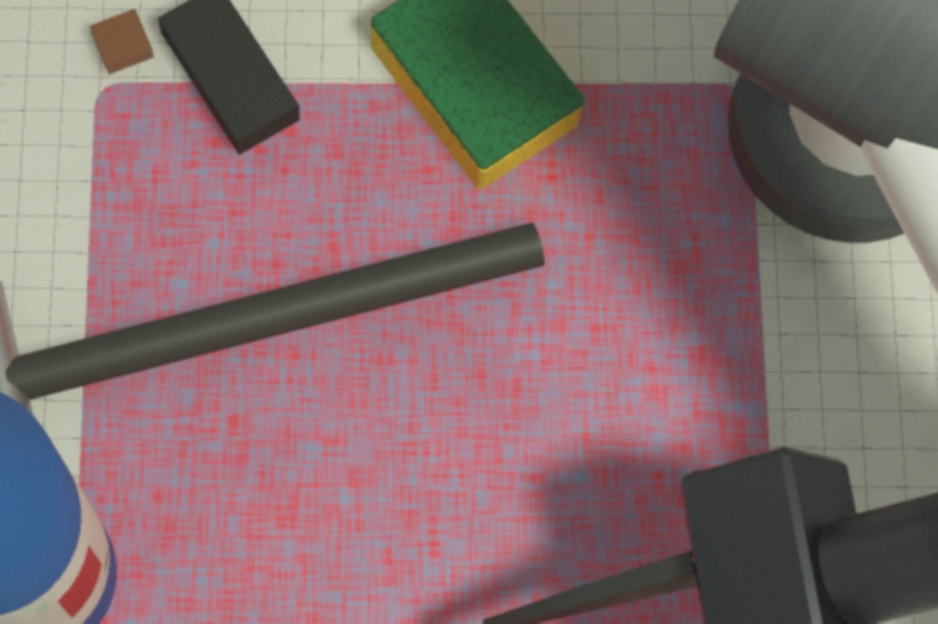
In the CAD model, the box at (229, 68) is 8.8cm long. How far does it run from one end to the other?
8.8cm
